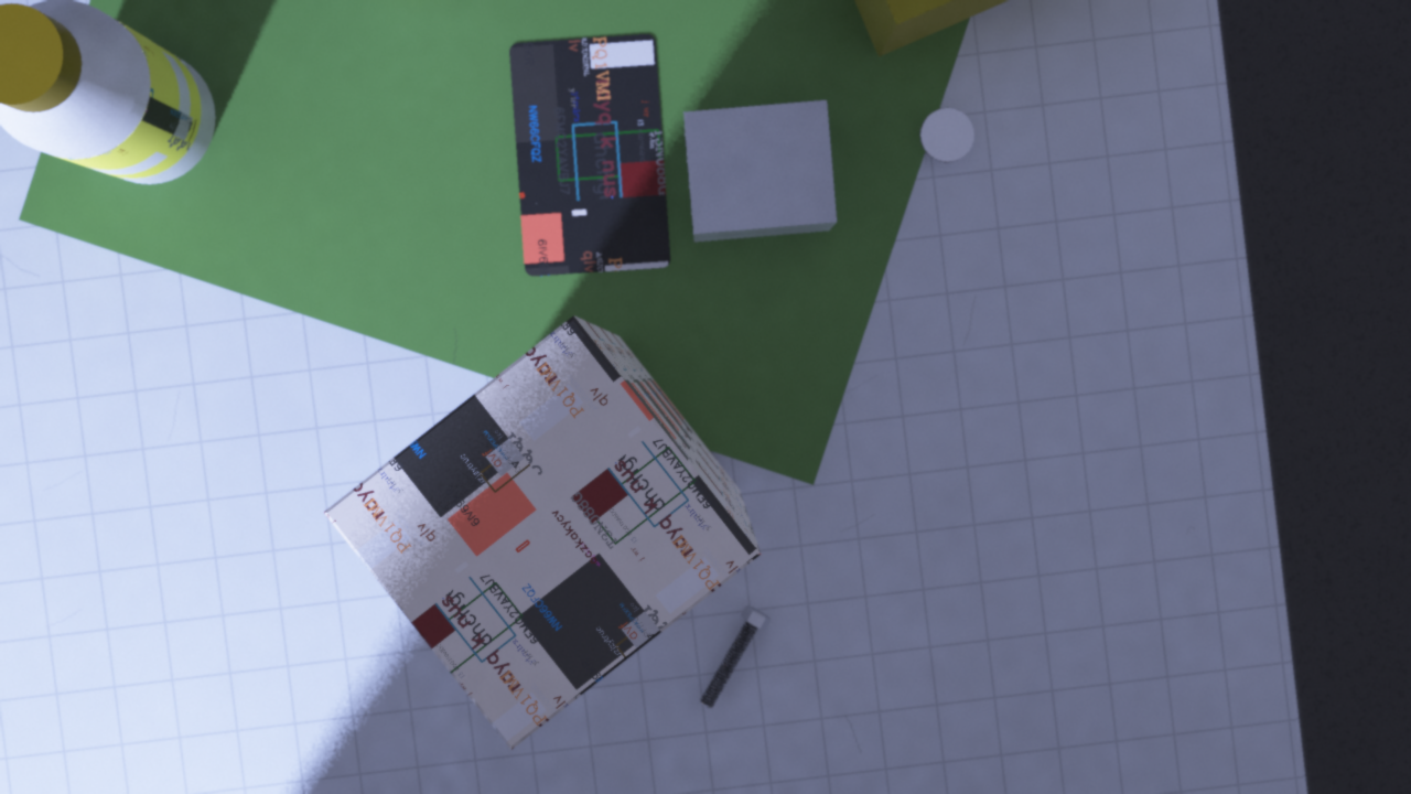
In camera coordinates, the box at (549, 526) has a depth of 13.3 in.
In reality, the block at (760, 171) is 1.9 in wide.
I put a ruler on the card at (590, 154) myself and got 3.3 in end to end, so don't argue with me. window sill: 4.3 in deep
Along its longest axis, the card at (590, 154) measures 3.3 in.
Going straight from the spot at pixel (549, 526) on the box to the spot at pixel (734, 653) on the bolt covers 7.8 in.
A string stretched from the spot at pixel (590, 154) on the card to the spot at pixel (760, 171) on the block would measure 2.7 in.
